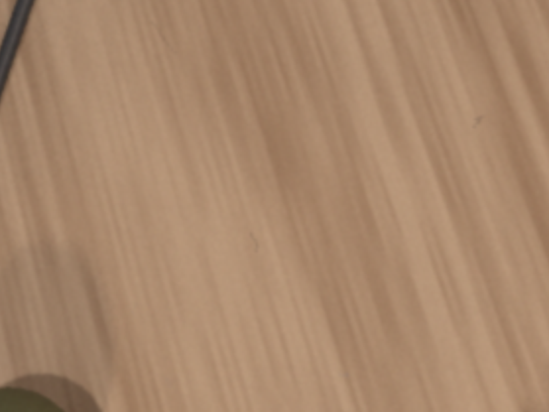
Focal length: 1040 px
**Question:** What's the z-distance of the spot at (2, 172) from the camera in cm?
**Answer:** 33.8

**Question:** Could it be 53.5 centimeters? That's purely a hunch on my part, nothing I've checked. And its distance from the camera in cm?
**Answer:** 33.8

